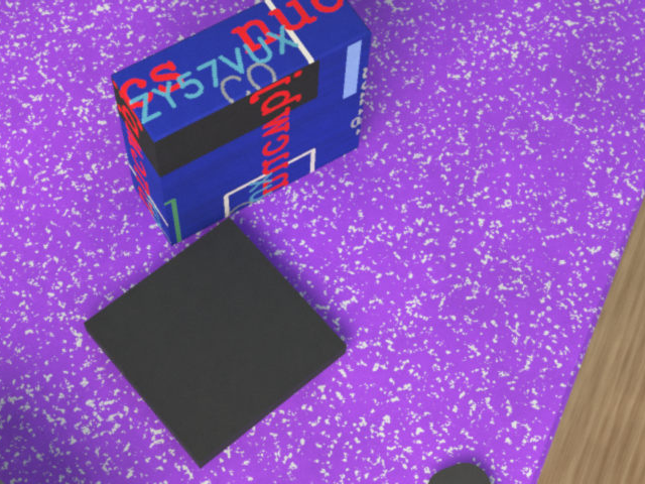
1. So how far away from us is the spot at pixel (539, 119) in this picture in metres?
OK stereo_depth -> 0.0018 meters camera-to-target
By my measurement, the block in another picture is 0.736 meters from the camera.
Roughly 0.491 meters. The 0.0018 meters figure must have the wrong number or unit.
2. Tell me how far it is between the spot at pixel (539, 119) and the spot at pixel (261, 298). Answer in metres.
0.132 meters.
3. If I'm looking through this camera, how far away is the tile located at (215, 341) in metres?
0.438 meters.
